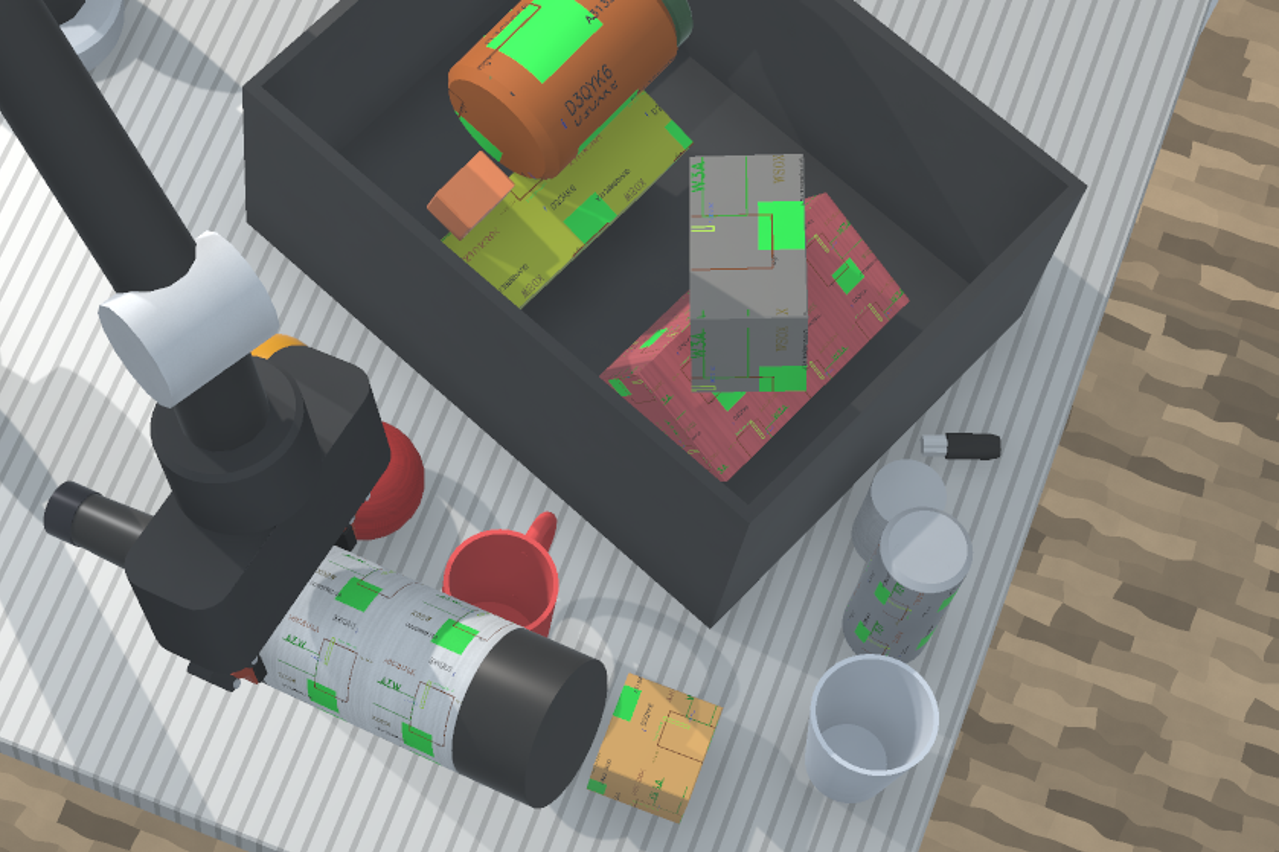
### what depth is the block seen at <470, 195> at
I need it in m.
1.76 metres

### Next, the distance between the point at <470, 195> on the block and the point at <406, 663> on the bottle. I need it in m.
0.45 metres

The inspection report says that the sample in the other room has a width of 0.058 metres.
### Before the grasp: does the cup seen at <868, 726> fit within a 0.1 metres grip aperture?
yes

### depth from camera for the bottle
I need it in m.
1.4 metres

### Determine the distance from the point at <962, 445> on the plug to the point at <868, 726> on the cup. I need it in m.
0.2 metres

